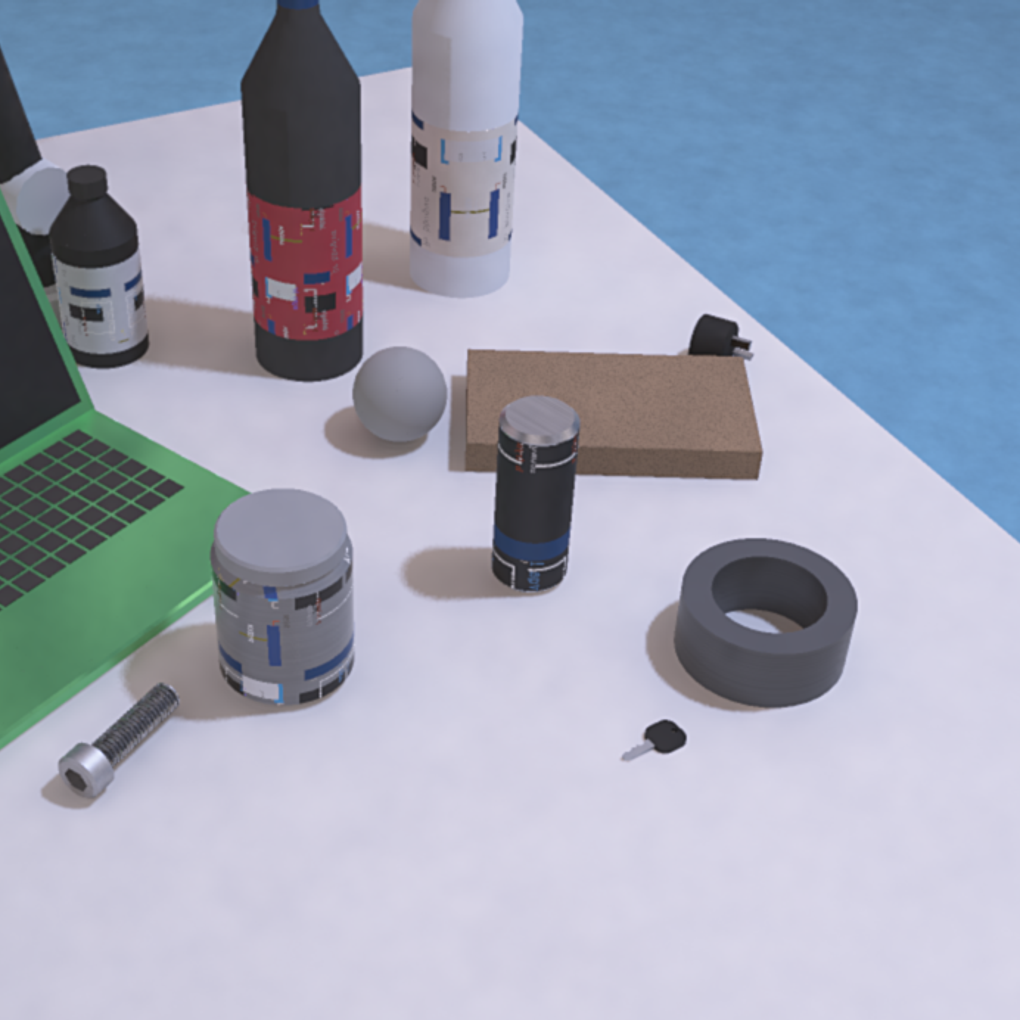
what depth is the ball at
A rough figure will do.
Around 127 centimeters

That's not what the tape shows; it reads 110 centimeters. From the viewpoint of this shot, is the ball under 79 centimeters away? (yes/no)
No

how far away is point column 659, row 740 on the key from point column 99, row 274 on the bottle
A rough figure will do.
Around 50 centimeters

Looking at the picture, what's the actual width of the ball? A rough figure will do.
Around 6 centimeters

